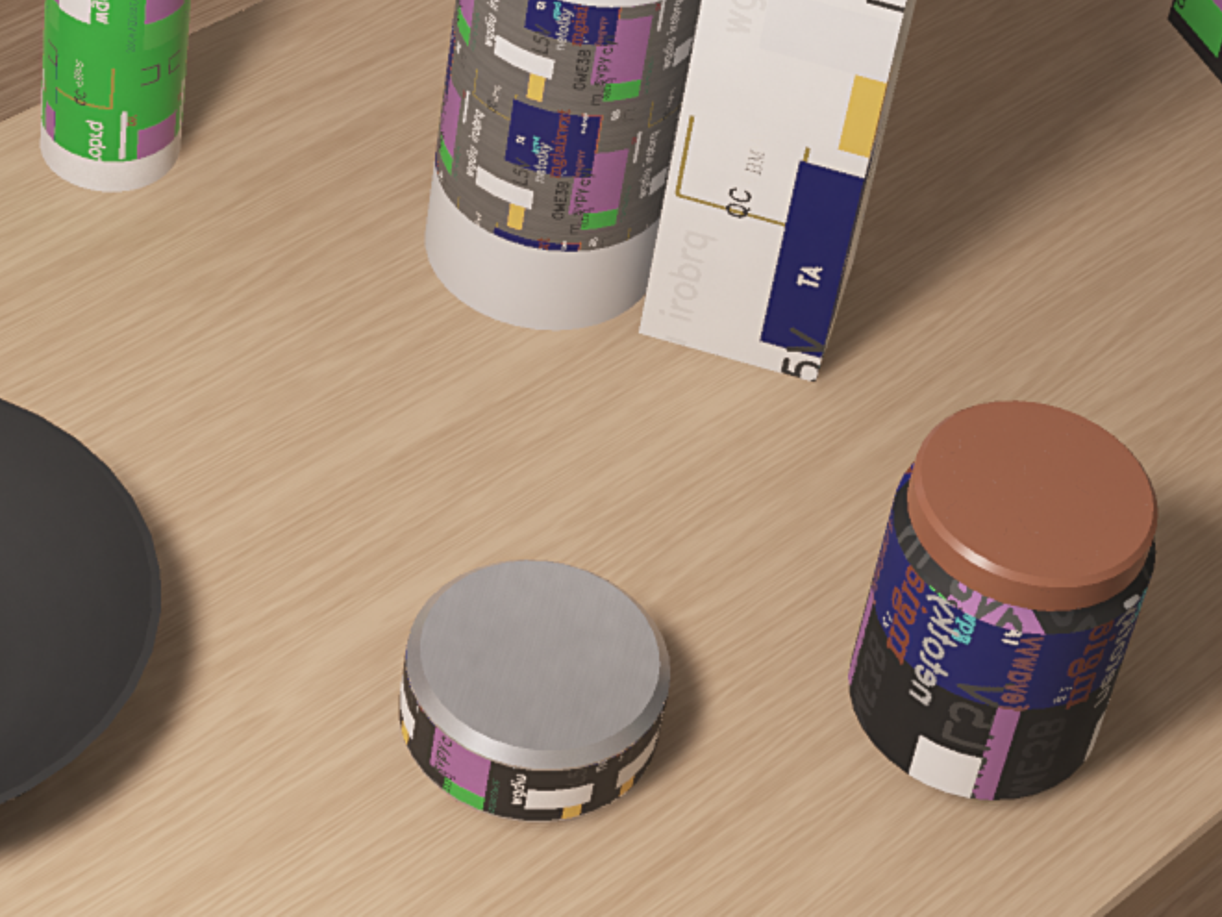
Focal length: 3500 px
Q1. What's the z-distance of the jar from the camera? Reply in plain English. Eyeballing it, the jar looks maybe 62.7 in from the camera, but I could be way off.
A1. Roughly 42.5 in from the viewpoint.

